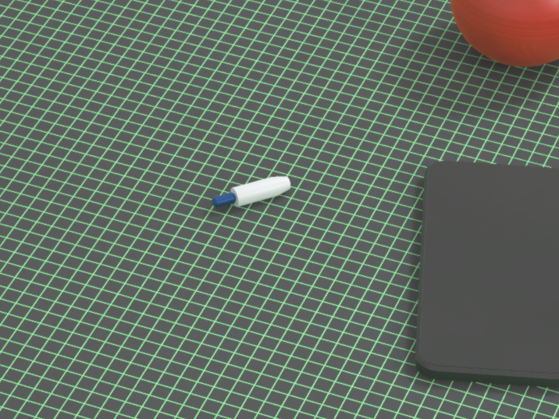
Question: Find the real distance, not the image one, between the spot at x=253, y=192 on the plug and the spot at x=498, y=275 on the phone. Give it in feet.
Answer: 0.4 ft

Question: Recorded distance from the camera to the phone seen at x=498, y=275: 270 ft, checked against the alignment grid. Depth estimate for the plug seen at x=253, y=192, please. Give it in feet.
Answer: 4.3 ft

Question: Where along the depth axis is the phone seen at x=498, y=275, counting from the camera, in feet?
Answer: 270 ft can't be right. It looks like about 4.2 ft.

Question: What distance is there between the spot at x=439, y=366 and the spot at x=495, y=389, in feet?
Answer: 0.1 ft

